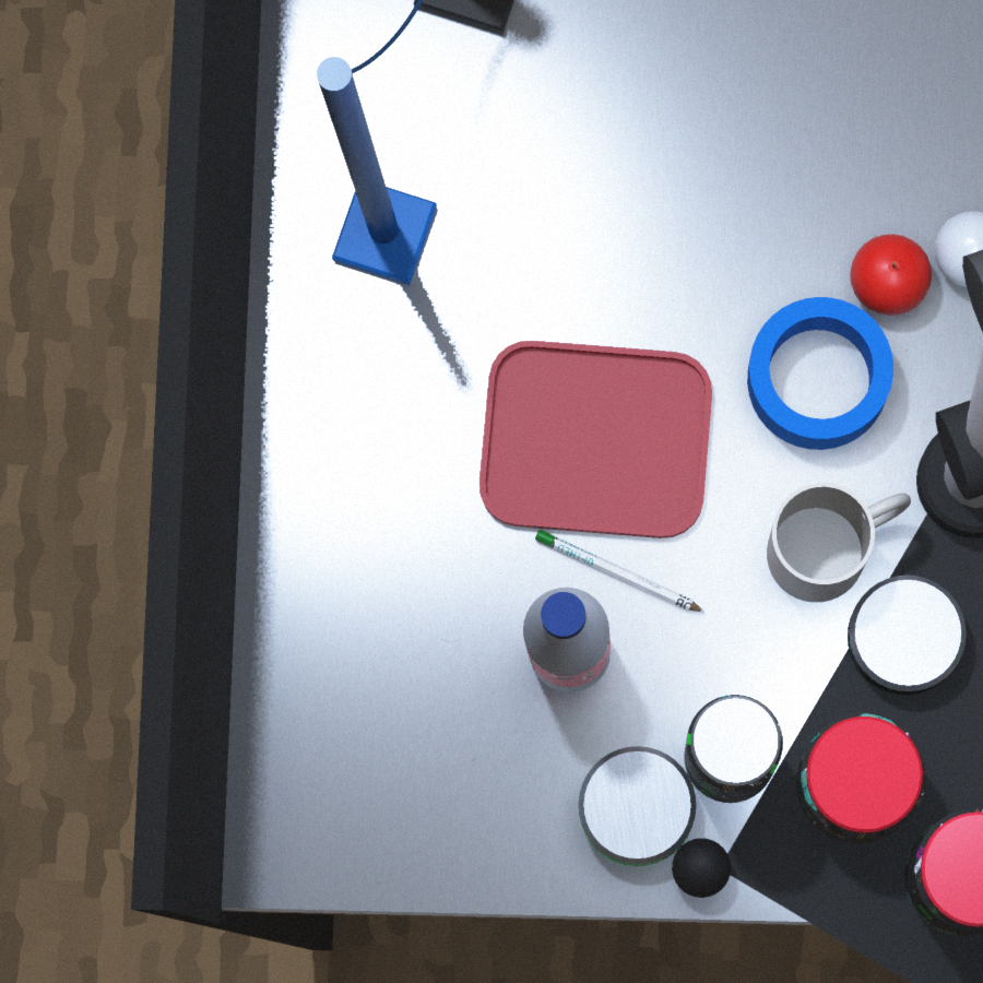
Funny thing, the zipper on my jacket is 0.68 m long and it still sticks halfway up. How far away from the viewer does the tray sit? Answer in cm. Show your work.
Actual size ≈ 16.6 cm
Endpoints: (484, 429), (707, 448)
Apparent size = √((707 - 484)² + (448 - 429)²) = 224 px
Focal length ≈ 3390 px
Distance = focal length × actual size / apparent size = 3390 × 16.6 / 224 = 251.2 cm
